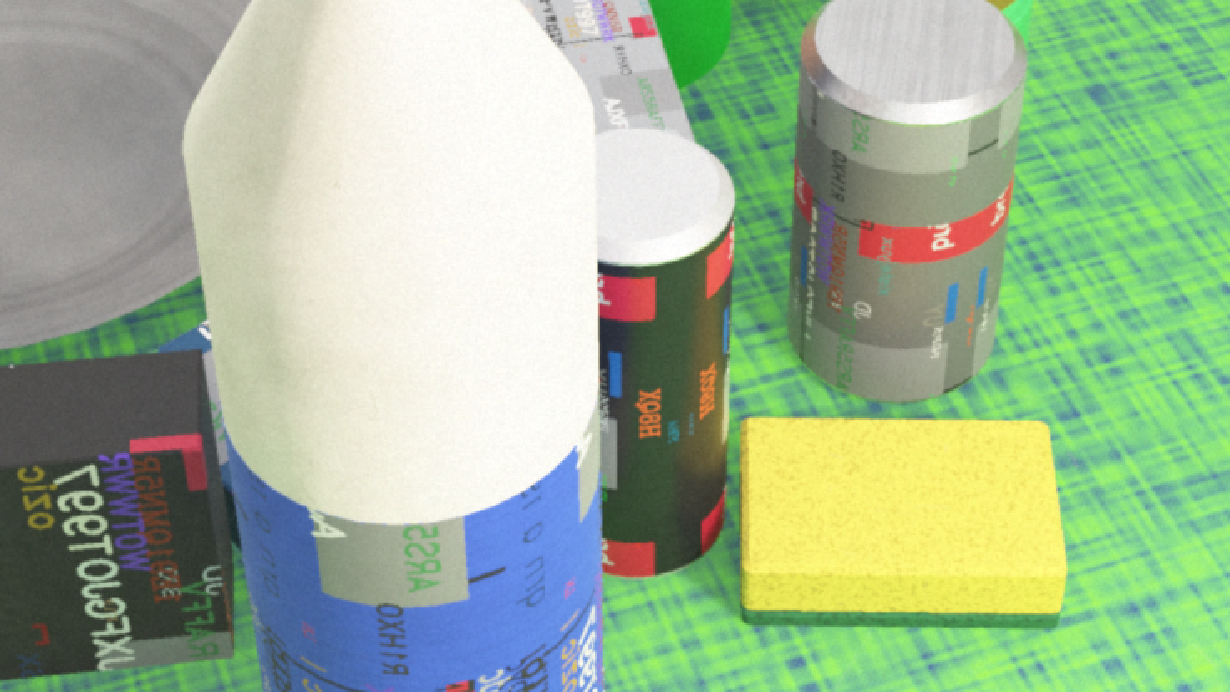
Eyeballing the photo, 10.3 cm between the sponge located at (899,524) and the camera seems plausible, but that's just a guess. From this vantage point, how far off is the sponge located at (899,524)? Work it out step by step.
Real span ≈ 9.1 cm
Edges: (740, 521), (1059, 525)
Apparent span = √((1059 - 740)² + (525 - 521)²) = 319 px
Focal length ≈ 2650 px
Distance from the camera = focal length · real span / apparent span = 2650 · 9.1 / 319 = 75.6 cm
